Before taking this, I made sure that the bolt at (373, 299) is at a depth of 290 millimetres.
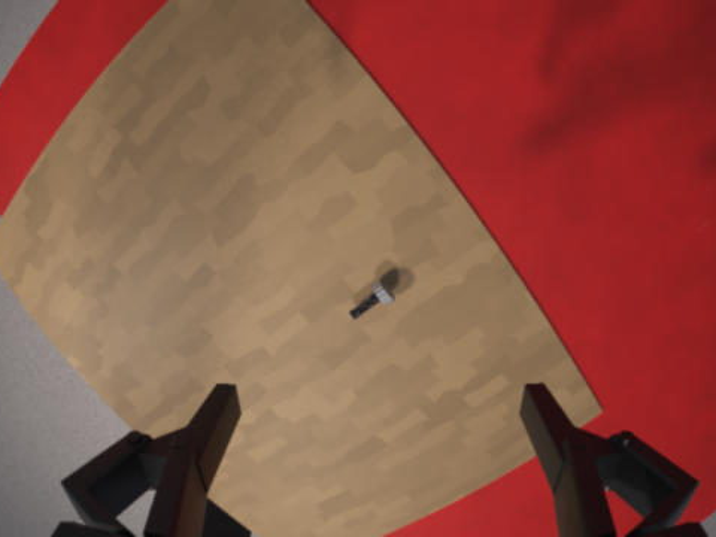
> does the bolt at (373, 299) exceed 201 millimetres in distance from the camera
Yep
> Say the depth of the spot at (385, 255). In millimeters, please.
292
